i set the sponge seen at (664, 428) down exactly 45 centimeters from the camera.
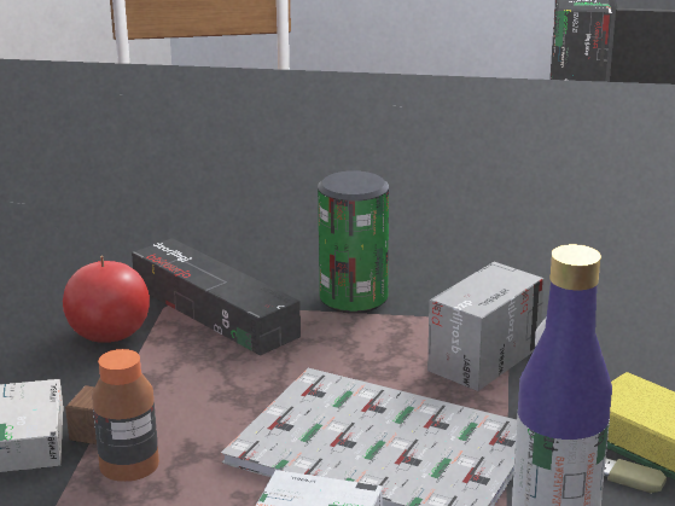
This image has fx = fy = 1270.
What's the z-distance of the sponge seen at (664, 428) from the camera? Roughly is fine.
45 centimeters.

